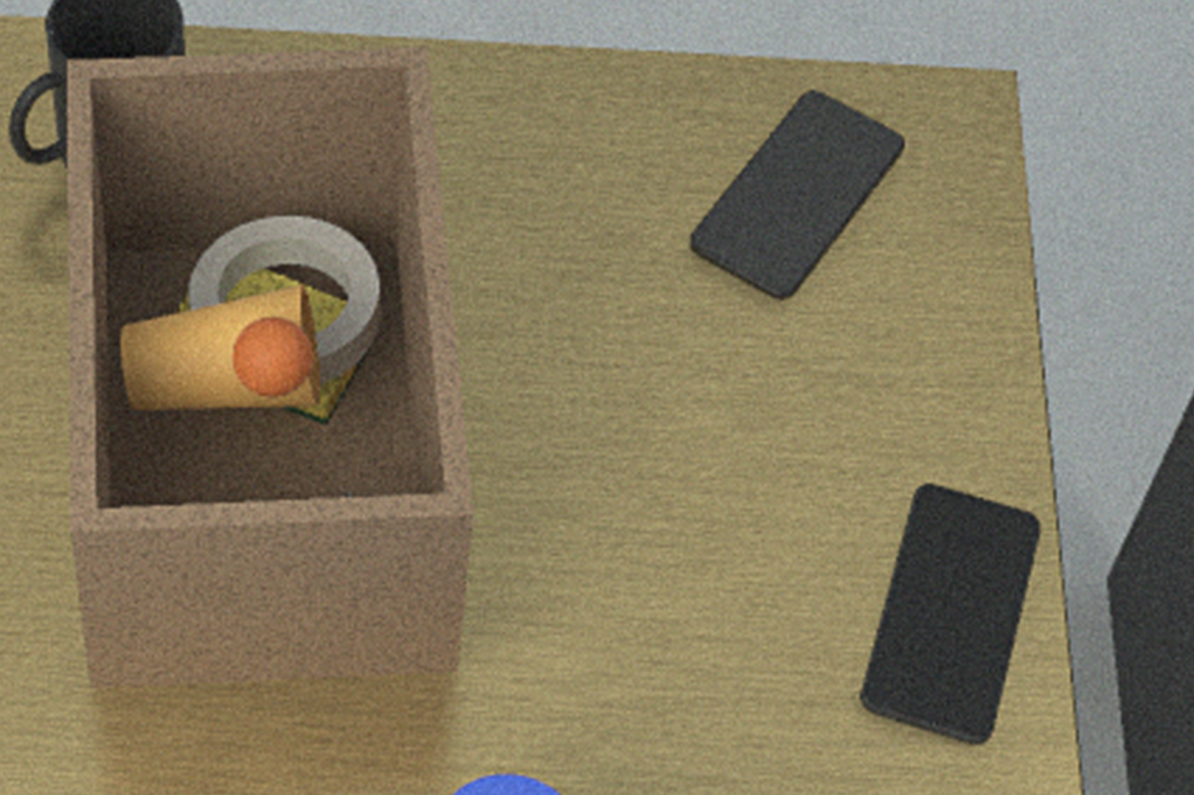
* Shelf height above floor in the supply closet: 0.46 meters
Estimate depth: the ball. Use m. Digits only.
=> 1.53
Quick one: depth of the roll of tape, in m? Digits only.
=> 1.69
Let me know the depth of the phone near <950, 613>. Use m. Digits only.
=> 1.6
